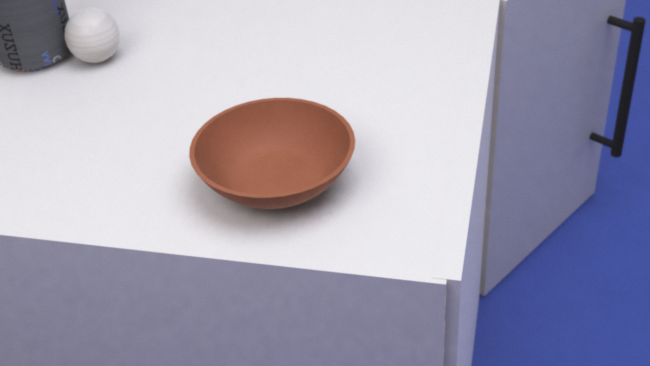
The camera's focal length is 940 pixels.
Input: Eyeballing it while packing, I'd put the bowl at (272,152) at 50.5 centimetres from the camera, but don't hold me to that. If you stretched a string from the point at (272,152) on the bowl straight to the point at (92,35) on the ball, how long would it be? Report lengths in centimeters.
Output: Approx. 17.6 cm
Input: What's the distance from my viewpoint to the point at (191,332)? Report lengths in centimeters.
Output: Approx. 56.9 cm
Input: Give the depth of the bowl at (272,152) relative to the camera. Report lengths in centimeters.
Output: Approx. 59 cm
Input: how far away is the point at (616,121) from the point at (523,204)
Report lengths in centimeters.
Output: Approx. 13.1 cm
